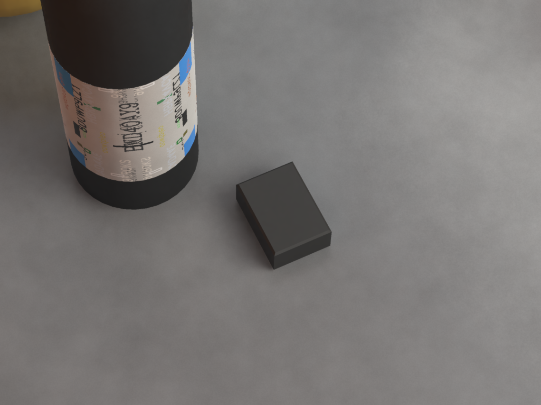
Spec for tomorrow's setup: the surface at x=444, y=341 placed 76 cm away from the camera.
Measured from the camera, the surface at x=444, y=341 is 108.2 cm away.
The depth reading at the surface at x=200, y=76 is 117.3 cm.
